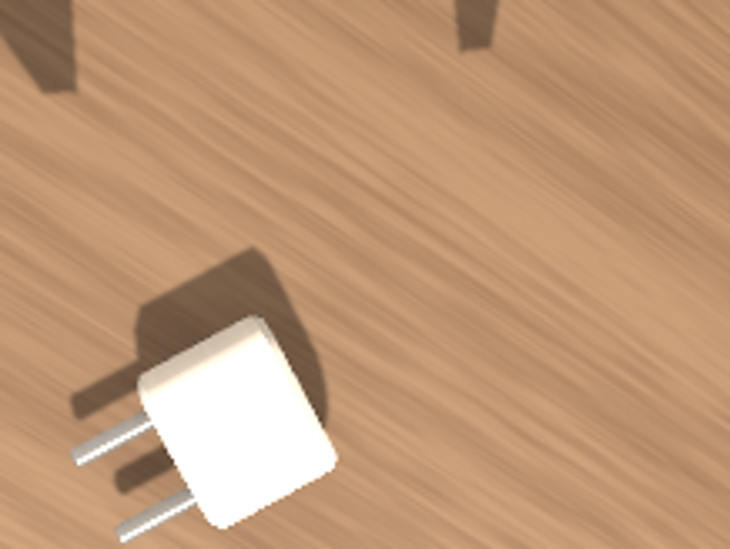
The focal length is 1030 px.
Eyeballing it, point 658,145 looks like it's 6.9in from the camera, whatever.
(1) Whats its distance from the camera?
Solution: 9.5in.
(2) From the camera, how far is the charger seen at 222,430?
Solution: 8.1in.
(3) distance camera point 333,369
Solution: 9in.
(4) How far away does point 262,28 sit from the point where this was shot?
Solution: 8.8in.
